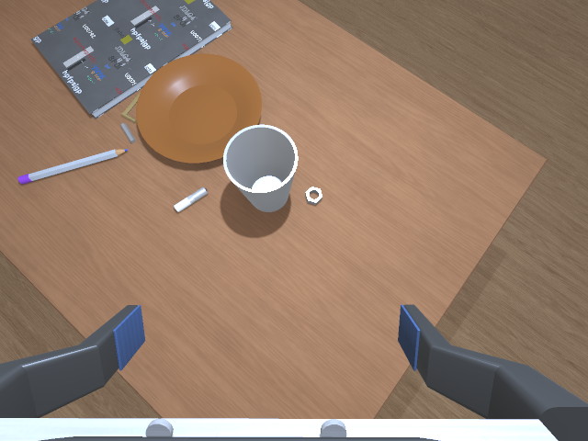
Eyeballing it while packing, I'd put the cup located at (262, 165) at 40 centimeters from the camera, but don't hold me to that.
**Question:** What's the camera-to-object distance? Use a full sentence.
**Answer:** In camera coordinates, the cup located at (262, 165) has a depth of 37.4 centimeters.

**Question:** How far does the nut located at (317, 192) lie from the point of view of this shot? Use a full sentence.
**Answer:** The depth of the nut located at (317, 192) is 39.1 centimeters.

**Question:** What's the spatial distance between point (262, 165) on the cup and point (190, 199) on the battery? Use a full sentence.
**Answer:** From point (262, 165) on the cup to point (190, 199) on the battery it is 10.1 centimeters.

